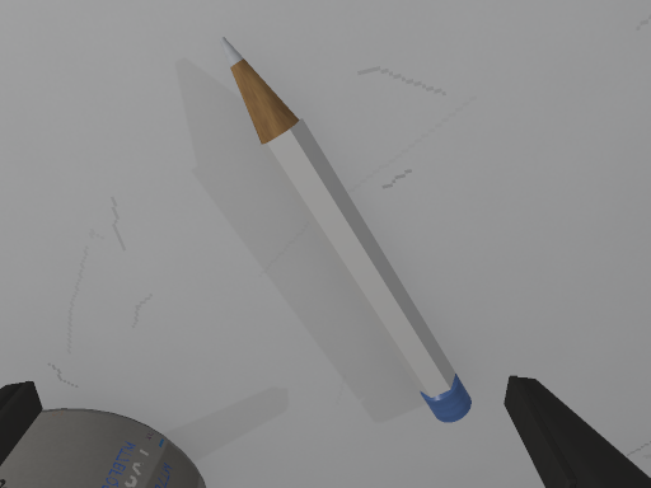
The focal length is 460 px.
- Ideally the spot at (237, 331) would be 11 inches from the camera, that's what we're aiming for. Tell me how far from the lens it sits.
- About 4.5 inches.
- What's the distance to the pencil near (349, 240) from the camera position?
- About 3.7 inches.
